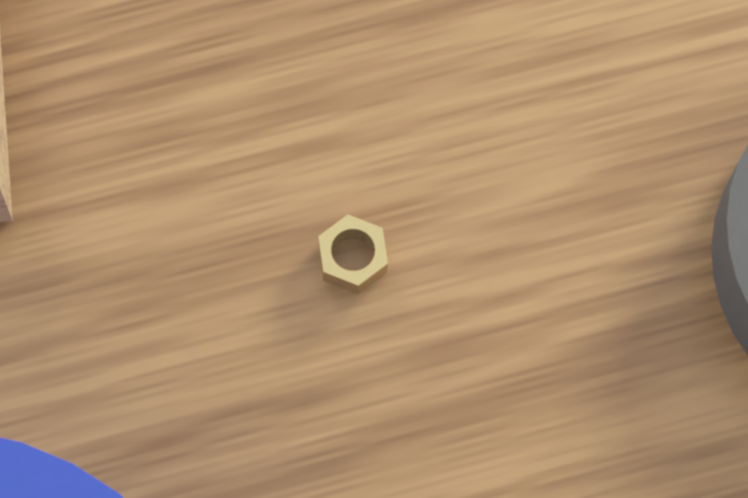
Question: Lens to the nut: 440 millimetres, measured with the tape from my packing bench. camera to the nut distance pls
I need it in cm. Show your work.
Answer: Distance = 44.0 cm (your figure)
So the depth is 44.0 cm.
